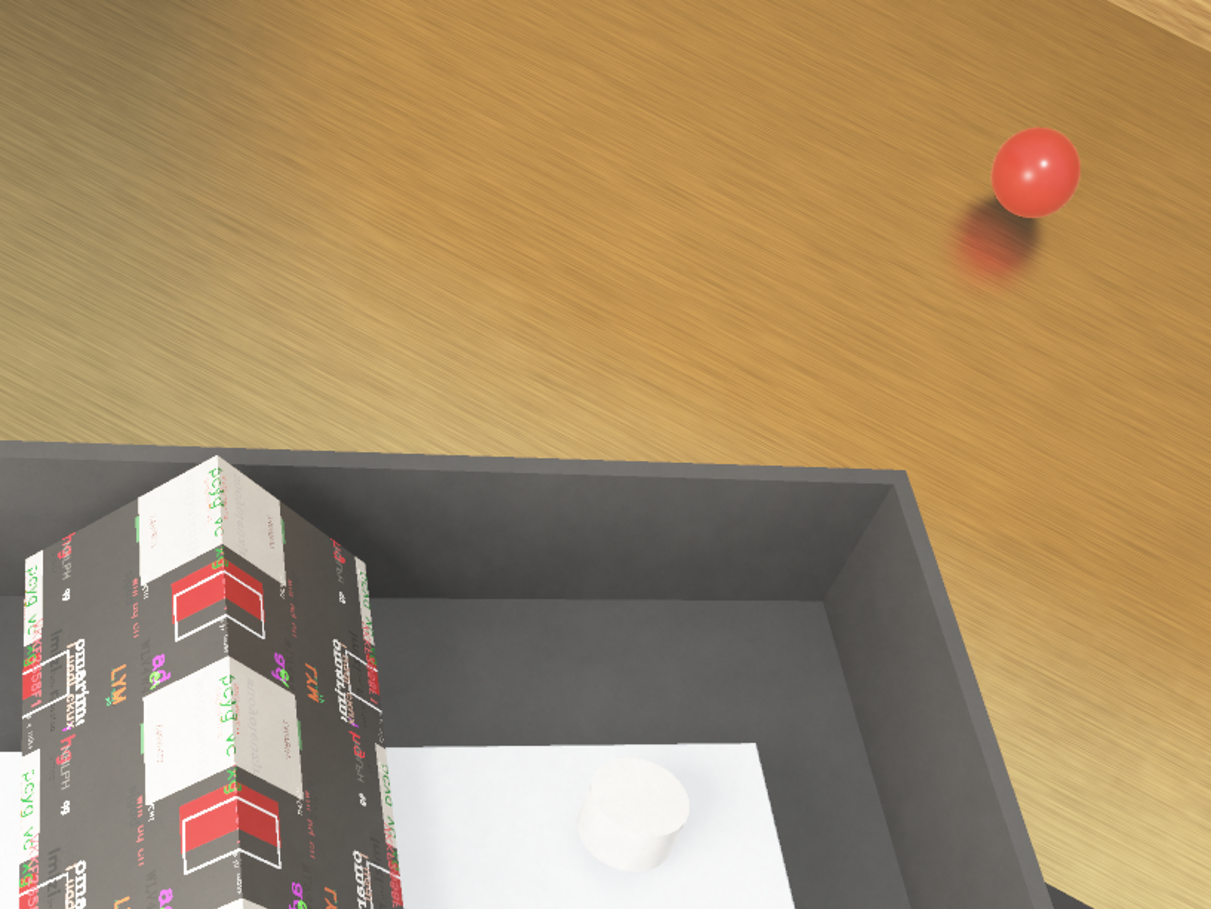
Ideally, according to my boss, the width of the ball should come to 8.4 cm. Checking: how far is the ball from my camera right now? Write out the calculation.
Actual size ≈ 4.1 cm
Edge pixels: (992, 172), (1079, 172)
Size in pixels = 1079 − 992 = 87 px
Focal length ≈ 1630 px
Distance = focal length × actual size ÷ size in pixels = 1630 × 4.1 ÷ 87 = 76.8 cm
